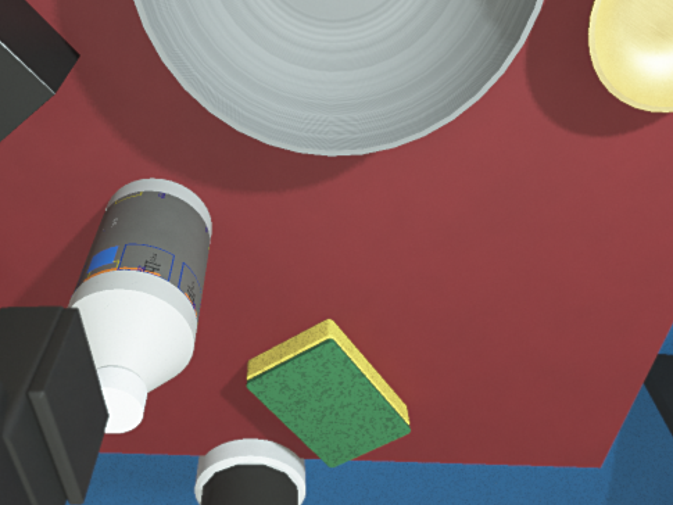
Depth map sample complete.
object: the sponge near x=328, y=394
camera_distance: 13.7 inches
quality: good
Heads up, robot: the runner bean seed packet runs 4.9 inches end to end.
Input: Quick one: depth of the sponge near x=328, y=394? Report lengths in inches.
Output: 13.7 inches
